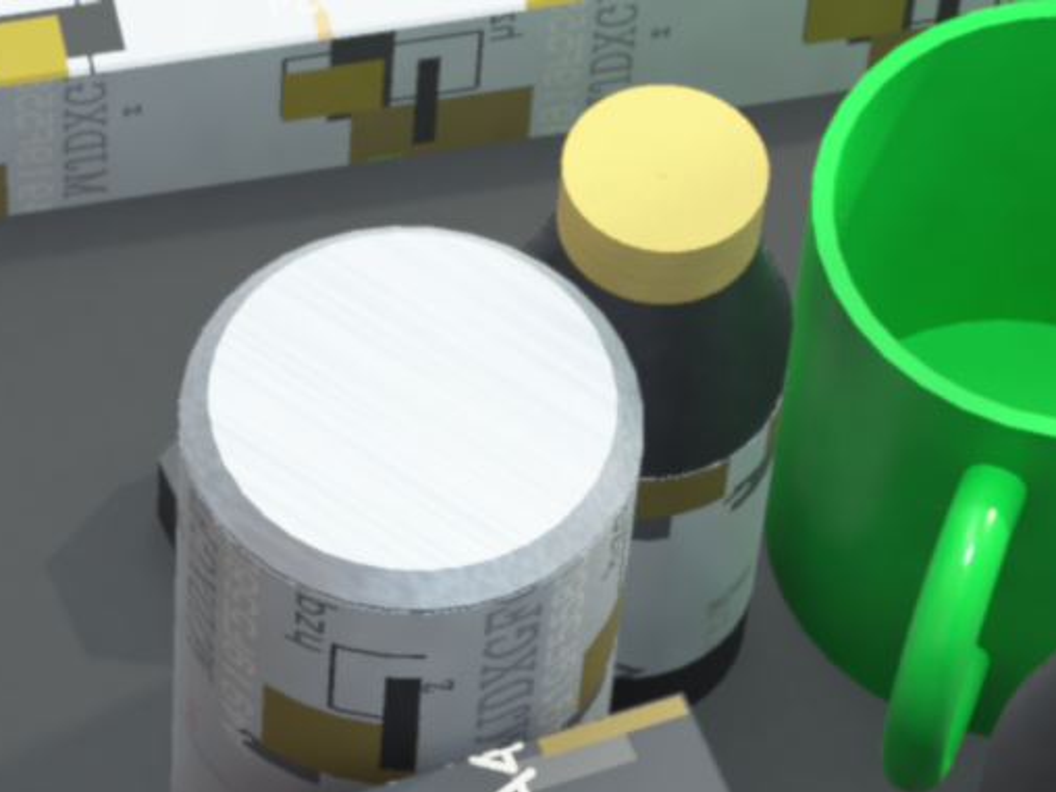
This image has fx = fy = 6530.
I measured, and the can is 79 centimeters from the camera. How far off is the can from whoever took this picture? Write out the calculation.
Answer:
Depth = 79.0 cm (given)
So the depth is 79.0 cm.
